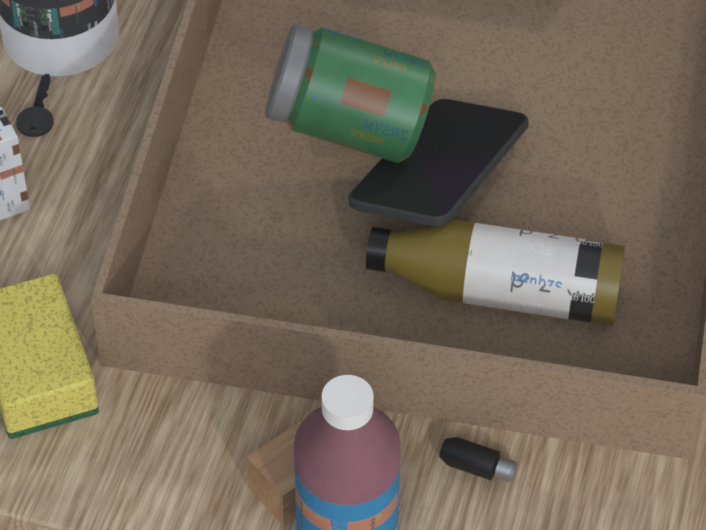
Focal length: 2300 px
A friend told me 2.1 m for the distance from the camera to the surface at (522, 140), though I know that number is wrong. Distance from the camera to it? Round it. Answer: 1.7 m.
